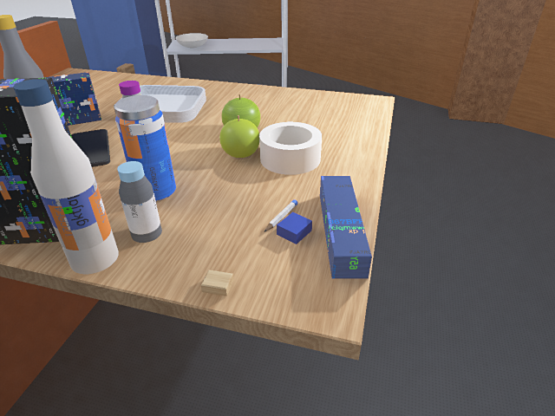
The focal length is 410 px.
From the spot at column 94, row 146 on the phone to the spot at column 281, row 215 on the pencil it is 0.417 metres.
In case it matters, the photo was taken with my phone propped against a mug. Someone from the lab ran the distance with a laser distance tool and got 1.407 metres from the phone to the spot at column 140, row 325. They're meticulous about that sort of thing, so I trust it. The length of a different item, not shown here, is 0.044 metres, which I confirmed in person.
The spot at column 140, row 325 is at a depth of 1.407 metres.
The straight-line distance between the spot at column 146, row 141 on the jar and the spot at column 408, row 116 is 2.522 metres.
